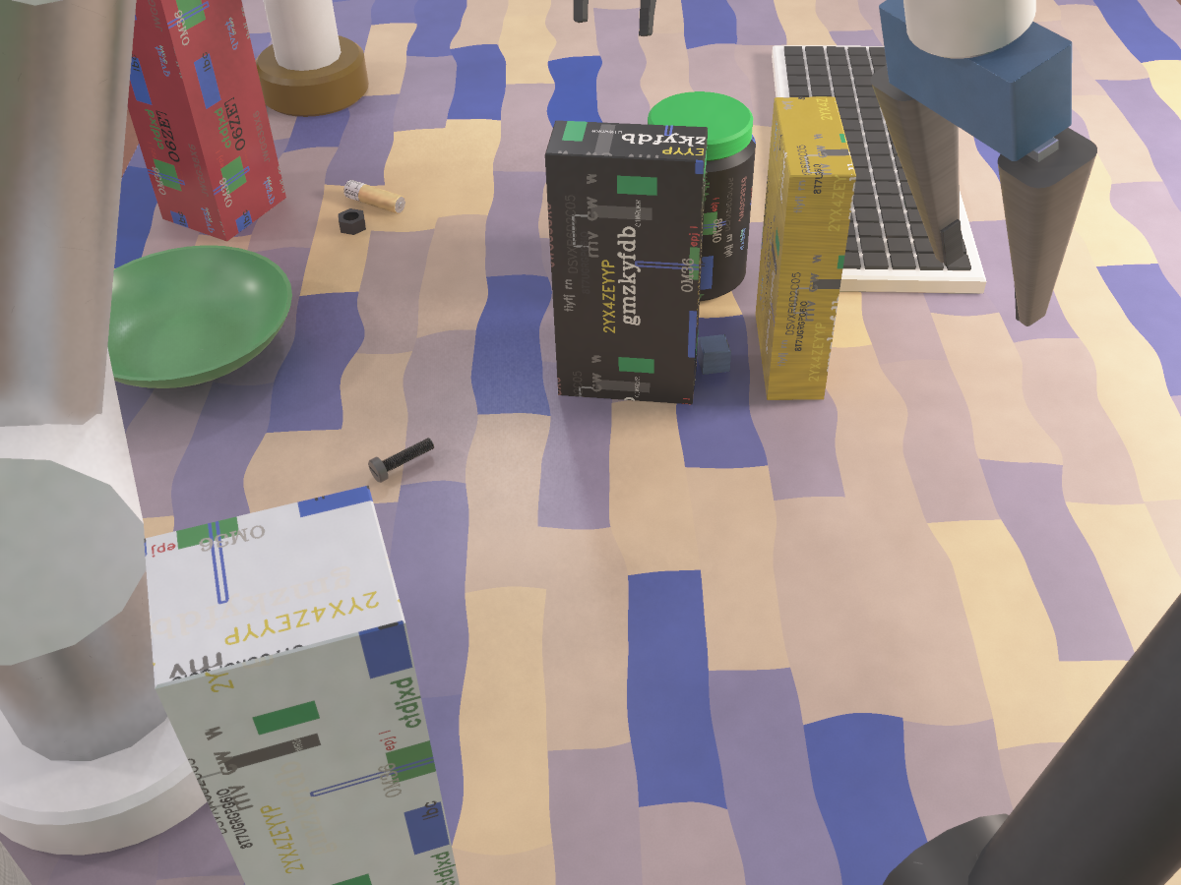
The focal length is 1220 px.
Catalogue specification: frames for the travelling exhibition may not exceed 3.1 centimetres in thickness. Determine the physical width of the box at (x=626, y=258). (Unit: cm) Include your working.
Distance from the camera ≈ 70.5 cm
Endpoints: (550, 258), (700, 265)
Apparent span = √((700 - 550)² + (265 - 258)²) = 150 px
Physical span = distance from the camera · apparent span / focal length = 70.5 · 150 / 1220 = 8.7 cm
